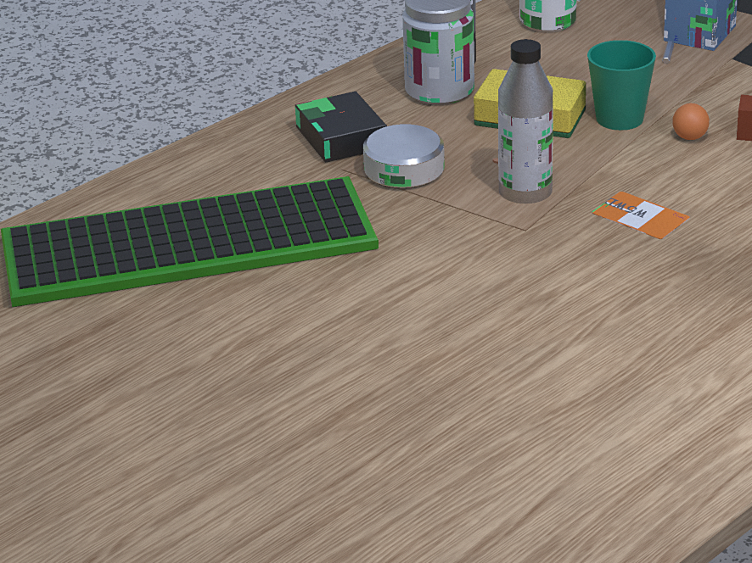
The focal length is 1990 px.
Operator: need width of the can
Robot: 8 cm
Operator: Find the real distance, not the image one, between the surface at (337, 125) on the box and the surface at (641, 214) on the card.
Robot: 35 cm
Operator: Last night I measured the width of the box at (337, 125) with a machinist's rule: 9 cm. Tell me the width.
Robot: 9 cm
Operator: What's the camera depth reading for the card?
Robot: 215 cm
